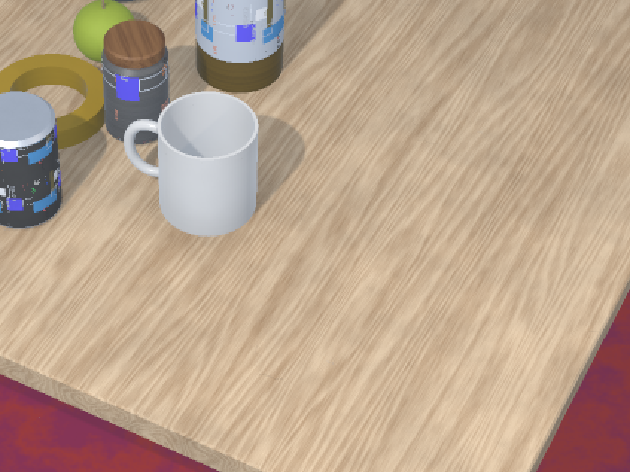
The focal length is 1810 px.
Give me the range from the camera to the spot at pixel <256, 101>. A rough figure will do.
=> The spot at pixel <256, 101> sits about 1.8 metres away.
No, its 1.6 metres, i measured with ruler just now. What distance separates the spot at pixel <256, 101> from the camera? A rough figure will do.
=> It's 1.6 metres.
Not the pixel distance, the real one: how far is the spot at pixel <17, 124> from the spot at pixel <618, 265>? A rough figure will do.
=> 0.5 metres
